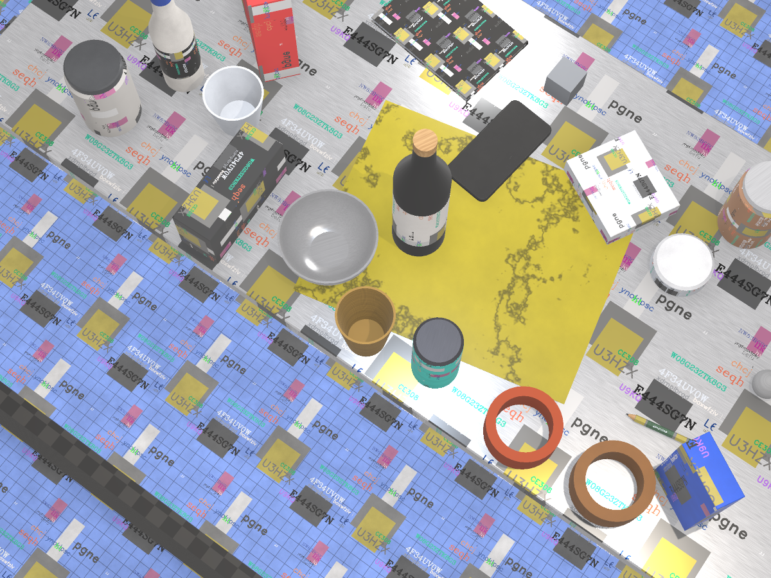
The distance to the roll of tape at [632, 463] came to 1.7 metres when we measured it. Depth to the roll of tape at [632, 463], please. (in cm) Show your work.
Distance from the camera = 170.0 cm (your figure)
There's nothing to calculate: the depth is 170.0 cm.
